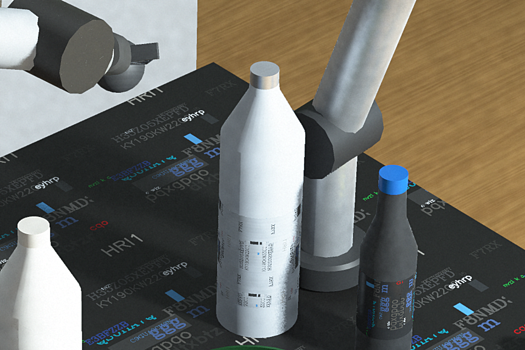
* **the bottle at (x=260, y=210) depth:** 3.1 m.
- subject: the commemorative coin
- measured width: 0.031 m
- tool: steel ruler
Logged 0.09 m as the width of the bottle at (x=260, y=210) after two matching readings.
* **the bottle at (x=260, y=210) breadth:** 0.09 m.
